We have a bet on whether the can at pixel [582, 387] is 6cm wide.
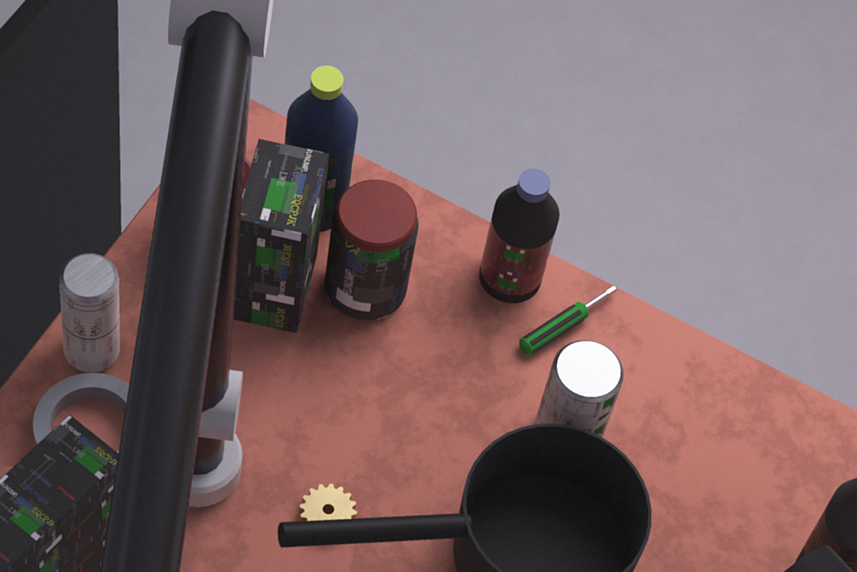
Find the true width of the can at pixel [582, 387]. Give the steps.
Distance from the camera ≈ 202.7 cm
Edge pixels: (548, 377), (616, 398)
Size in the image = √((616 - 548)² + (398 - 377)²) = 71 px
Focal length ≈ 2230 px
Physical size = distance from the camera × size in the image / focal length = 202.7 × 71 / 2230 = 6.5 cm
